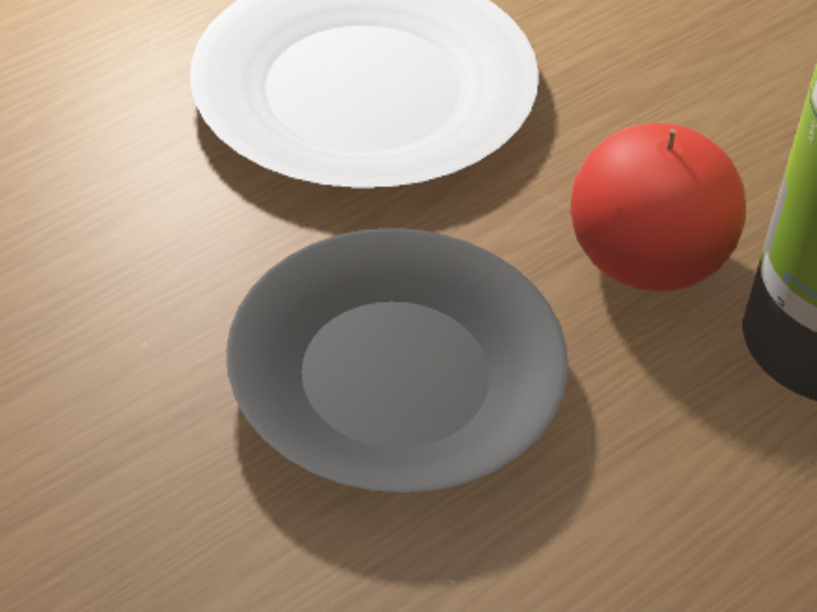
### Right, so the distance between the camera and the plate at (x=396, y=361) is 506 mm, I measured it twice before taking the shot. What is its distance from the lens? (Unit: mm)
506 mm

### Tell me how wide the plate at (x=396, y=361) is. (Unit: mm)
112 mm

